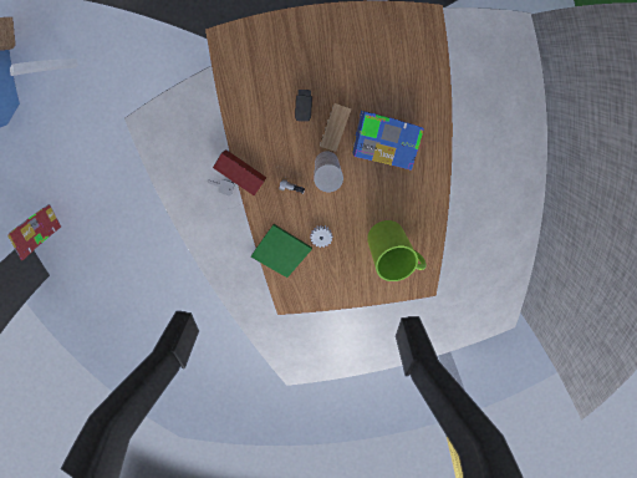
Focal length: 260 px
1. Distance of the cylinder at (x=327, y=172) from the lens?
Approximately 331 millimetres.
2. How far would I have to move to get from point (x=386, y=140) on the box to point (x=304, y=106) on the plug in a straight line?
Approximately 127 millimetres.
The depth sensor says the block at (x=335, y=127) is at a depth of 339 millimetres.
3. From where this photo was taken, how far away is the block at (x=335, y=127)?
339 millimetres.
